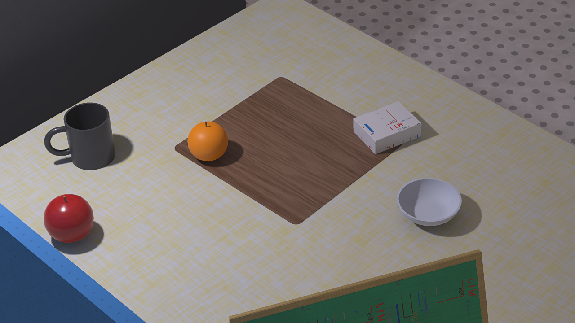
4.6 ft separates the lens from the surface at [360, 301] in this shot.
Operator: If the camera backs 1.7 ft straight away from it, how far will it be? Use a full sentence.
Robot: It works out to 6.3 ft.
